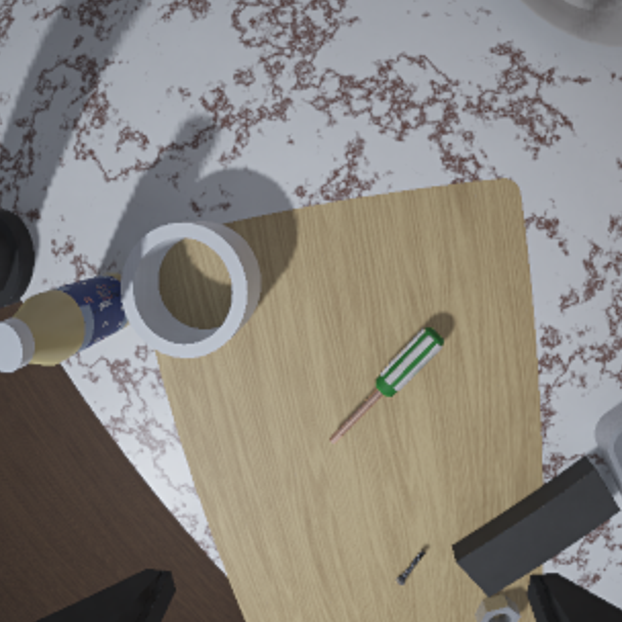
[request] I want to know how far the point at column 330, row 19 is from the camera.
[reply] 35.7 cm
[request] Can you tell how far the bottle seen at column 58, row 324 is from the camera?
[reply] 30.2 cm
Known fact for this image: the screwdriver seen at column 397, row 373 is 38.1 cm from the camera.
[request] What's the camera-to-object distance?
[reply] 38.1 cm
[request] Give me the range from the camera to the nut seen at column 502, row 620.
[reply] 42.9 cm
